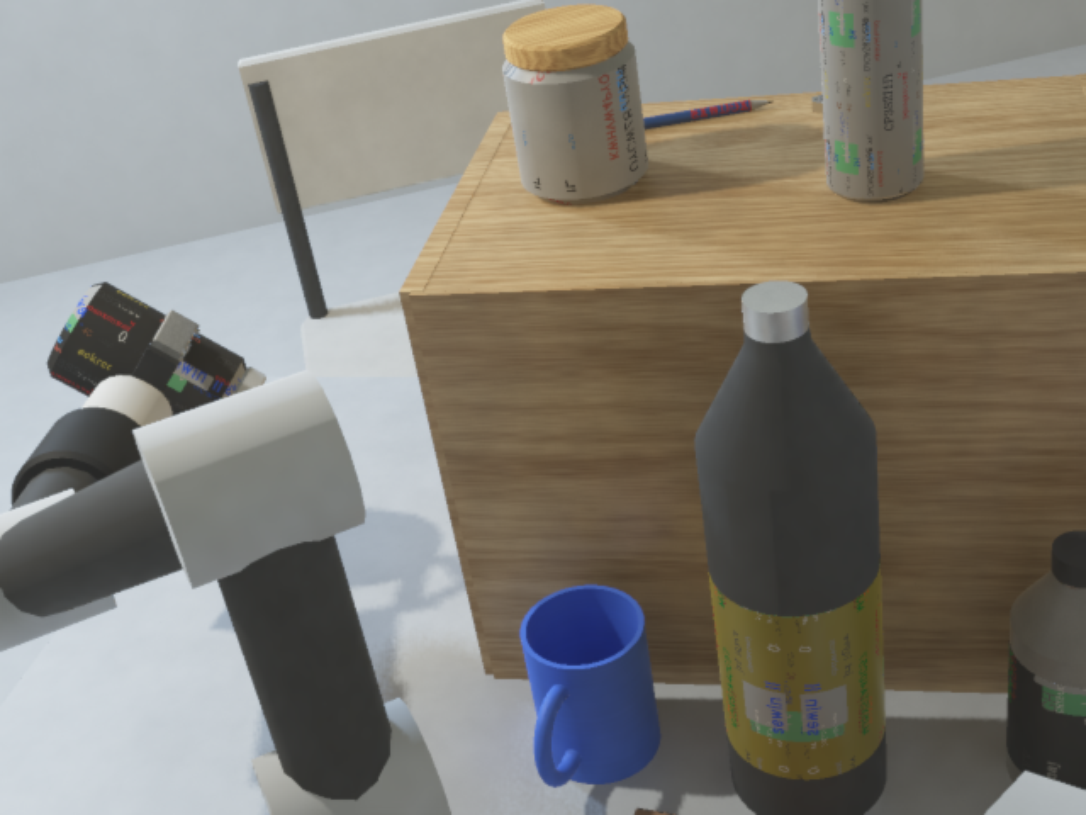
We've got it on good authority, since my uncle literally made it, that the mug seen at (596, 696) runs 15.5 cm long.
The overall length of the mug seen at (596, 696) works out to 15.5 cm.
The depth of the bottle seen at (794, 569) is 97.1 cm.
